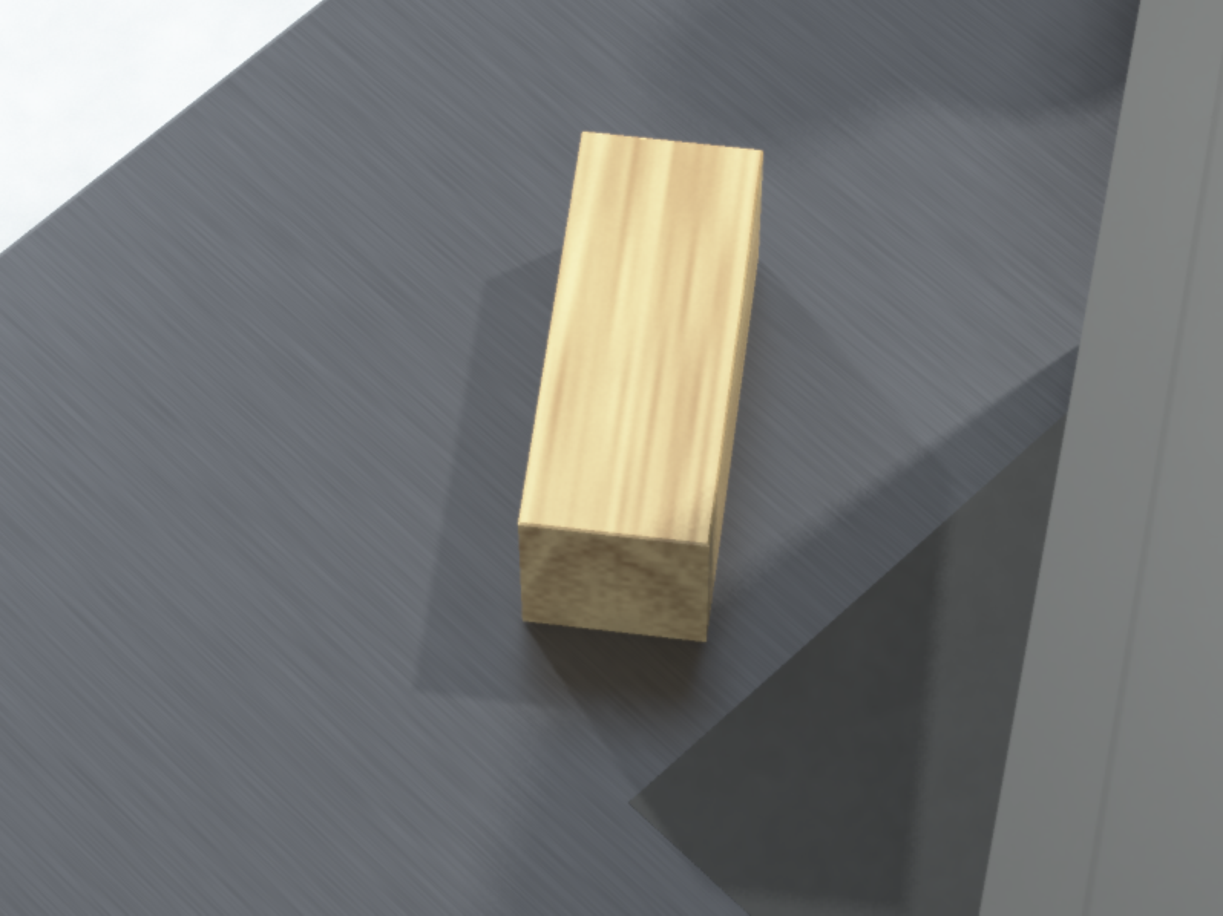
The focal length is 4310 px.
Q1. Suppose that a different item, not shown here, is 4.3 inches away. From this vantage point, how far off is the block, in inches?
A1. 30.6 inches

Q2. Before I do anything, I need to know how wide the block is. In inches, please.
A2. 1.4 inches

